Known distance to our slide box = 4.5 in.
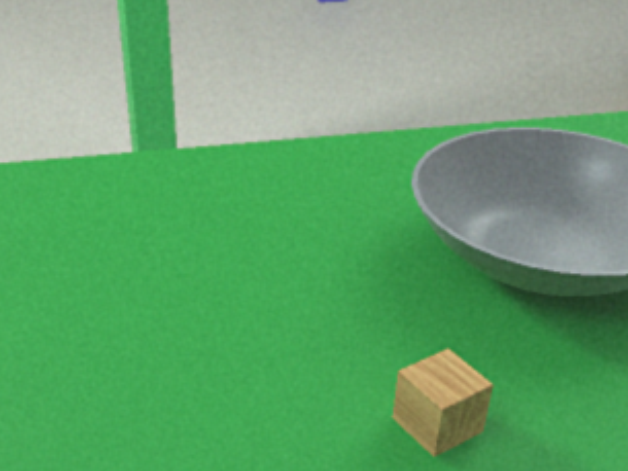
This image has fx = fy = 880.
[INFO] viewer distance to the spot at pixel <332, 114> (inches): 111.5
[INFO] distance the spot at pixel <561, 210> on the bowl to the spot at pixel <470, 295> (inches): 4.3
